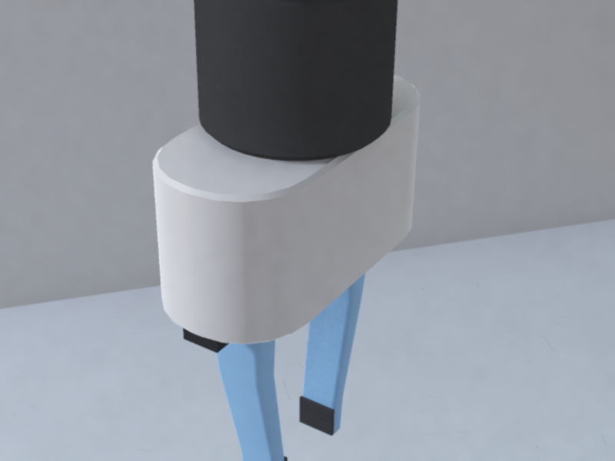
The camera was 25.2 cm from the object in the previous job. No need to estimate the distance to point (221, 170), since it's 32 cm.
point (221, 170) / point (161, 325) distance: 49.2 cm
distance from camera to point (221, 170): 32 cm
